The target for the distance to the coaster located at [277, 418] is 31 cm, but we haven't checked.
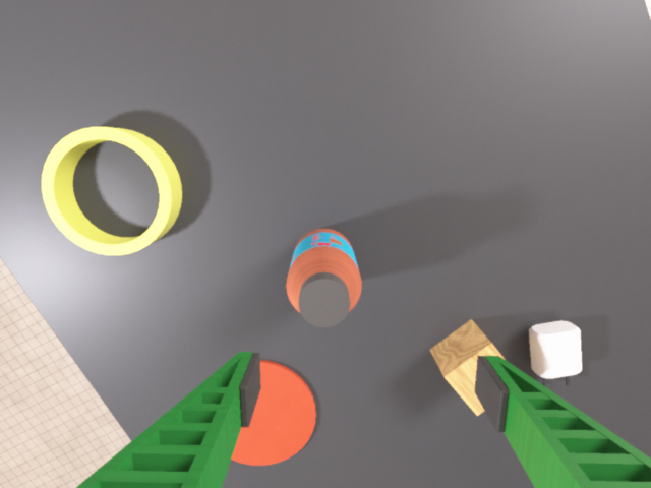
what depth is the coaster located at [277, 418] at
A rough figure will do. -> Depth: 37 cm.
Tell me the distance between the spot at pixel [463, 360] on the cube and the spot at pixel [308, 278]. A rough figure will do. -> I'd say 15 cm.
